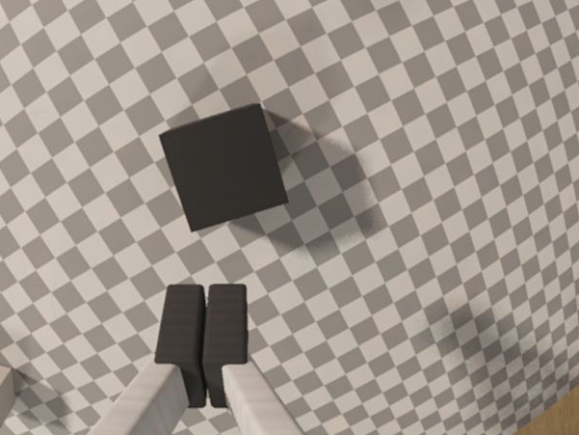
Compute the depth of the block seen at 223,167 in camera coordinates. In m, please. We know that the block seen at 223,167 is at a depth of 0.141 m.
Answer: 0.141
